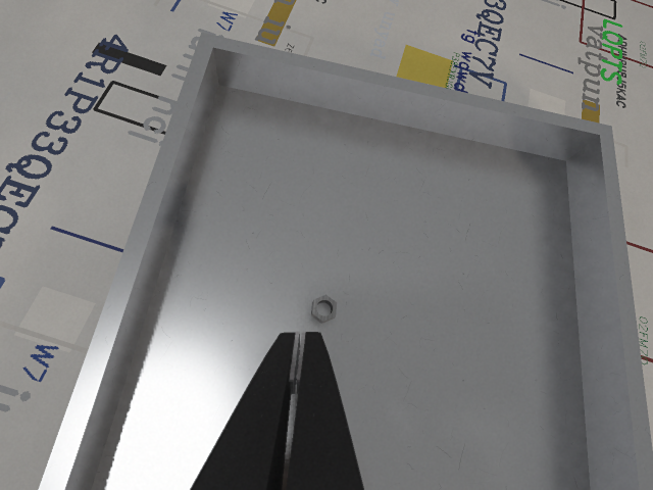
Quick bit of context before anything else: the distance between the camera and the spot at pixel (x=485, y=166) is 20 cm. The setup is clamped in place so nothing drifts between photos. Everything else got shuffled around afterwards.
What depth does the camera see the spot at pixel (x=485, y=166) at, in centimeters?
20 cm, going by the figure you gave.
